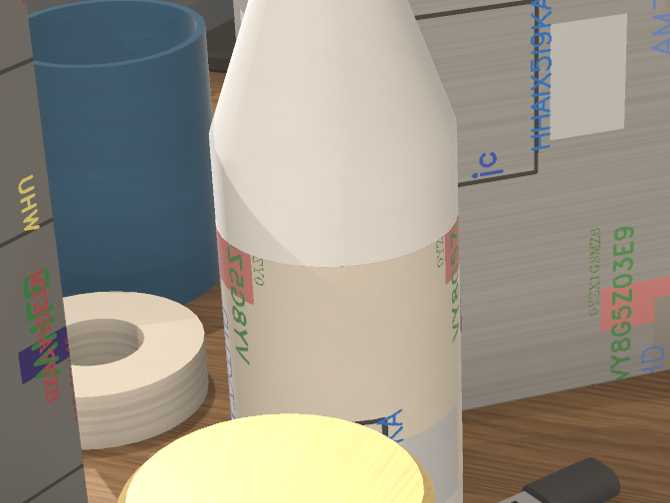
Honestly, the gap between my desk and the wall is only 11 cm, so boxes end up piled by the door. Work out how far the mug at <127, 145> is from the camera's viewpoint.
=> 63 cm.
